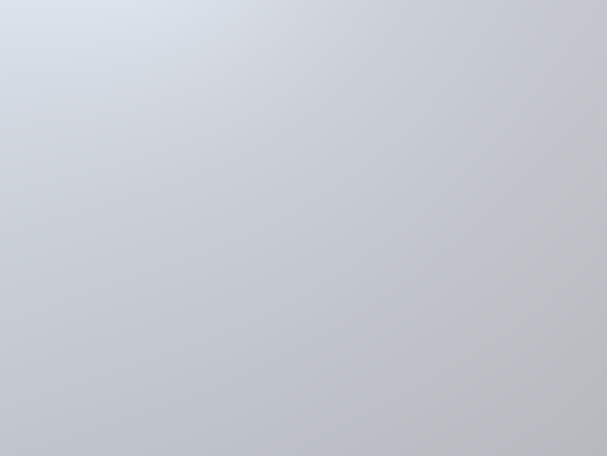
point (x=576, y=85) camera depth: 0.208 m
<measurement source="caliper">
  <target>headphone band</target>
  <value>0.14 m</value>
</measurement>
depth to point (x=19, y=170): 0.262 m
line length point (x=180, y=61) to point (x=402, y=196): 0.084 m
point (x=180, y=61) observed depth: 0.243 m
